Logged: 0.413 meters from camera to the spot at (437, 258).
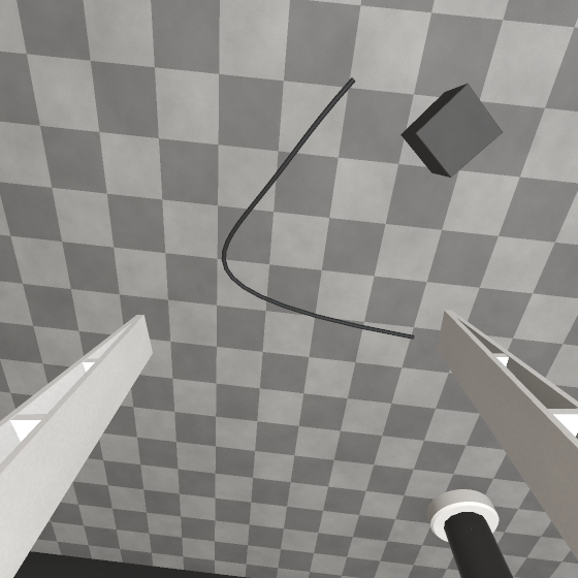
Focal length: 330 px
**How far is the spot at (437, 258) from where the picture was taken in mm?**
413mm.

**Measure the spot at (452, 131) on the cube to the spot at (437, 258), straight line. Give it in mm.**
Straight line: 155mm.

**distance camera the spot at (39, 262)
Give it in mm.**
445mm from the camera.

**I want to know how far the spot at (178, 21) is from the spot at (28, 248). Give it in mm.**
335mm

